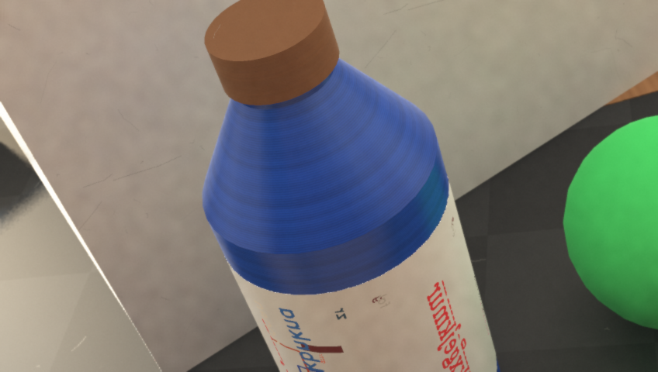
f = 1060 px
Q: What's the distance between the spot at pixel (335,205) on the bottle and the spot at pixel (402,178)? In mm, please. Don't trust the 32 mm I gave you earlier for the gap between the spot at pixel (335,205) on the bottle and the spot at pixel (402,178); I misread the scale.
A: 18 mm.
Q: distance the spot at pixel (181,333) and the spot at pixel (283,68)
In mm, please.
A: 158 mm.
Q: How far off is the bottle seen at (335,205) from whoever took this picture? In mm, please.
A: 255 mm.
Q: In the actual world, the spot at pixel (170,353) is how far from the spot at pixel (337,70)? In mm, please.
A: 156 mm.
